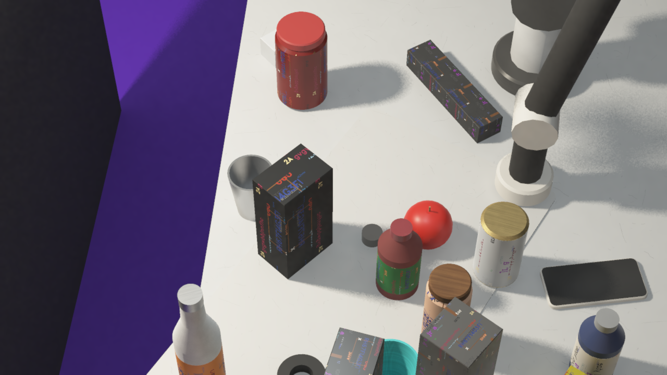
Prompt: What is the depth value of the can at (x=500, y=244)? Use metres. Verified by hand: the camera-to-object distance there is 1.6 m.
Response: 1.6 m.

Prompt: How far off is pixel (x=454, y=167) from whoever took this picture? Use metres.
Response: 1.81 m.

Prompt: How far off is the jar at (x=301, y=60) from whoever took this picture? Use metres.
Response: 1.79 m.

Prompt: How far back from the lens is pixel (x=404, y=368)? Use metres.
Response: 1.57 m.

